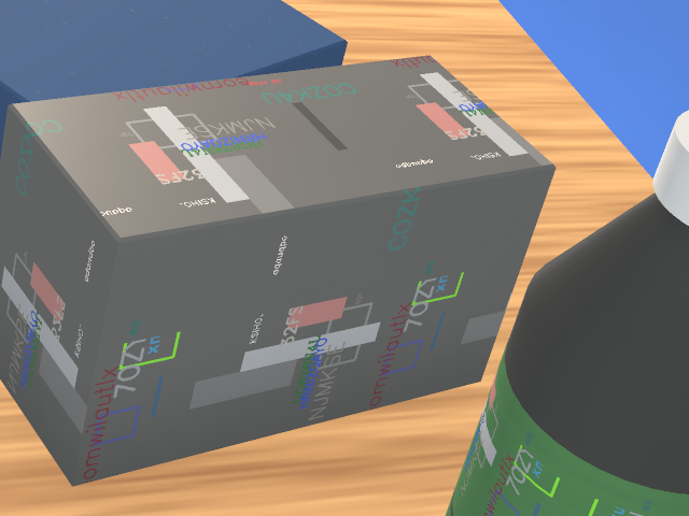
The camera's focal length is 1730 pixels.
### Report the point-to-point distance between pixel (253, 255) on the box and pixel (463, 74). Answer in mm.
The distance from pixel (253, 255) on the box to pixel (463, 74) is 269 mm.

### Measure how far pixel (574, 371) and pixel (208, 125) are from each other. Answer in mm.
Going straight from pixel (574, 371) to pixel (208, 125) covers 143 mm.

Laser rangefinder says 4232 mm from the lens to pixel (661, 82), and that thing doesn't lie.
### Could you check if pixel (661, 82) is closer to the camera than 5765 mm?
Yes.

